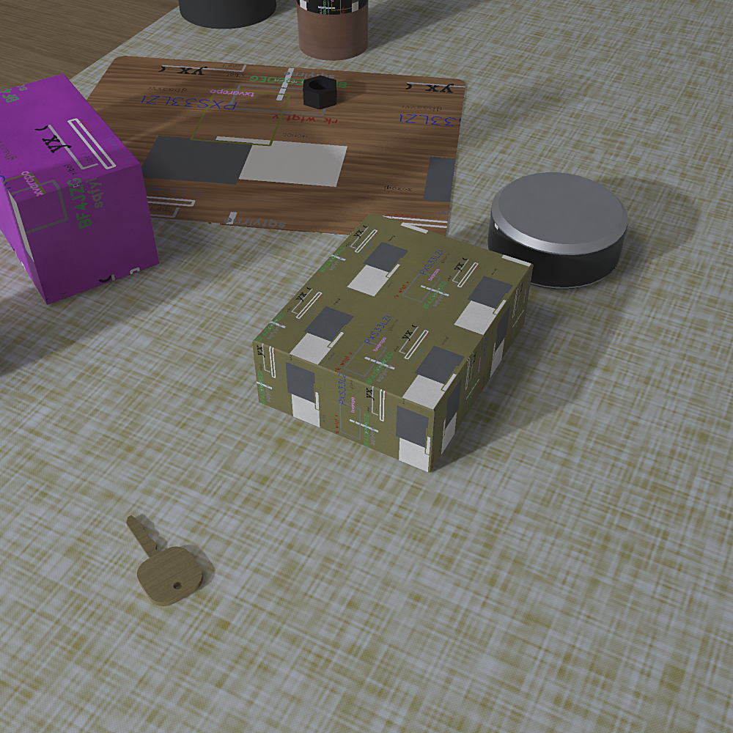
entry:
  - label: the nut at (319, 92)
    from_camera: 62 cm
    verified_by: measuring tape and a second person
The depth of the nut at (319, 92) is 62 cm.
